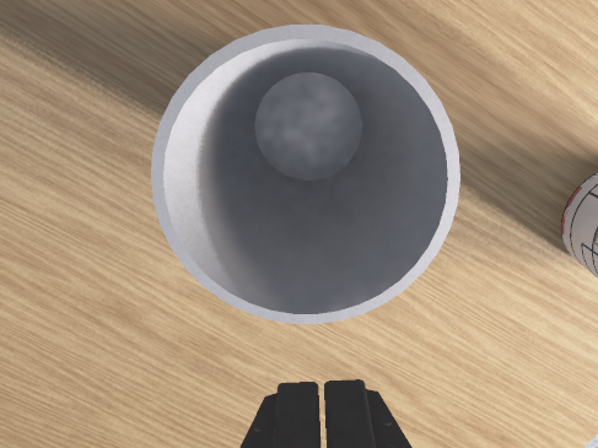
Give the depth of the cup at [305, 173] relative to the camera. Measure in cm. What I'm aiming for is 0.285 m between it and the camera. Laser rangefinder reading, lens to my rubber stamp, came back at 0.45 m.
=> 21.9 cm
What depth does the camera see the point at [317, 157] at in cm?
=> 21.6 cm
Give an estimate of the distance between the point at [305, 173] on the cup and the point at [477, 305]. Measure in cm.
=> 11 cm
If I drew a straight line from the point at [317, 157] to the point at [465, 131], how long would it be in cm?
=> 6.7 cm
